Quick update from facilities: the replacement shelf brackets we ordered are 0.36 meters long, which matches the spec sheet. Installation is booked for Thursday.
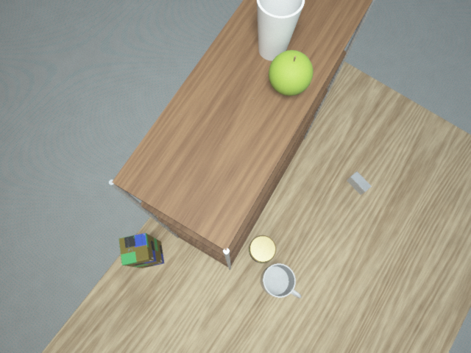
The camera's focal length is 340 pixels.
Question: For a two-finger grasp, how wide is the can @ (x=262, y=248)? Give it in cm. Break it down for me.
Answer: Depth: about 107.0 cm
Edge pixels: (249, 249), (275, 249)
Apparent size = 275 - 249 = 26 px
Physical size = depth * apparent size / focal length = 107.0 * 26 / 340 = 8.2 cm
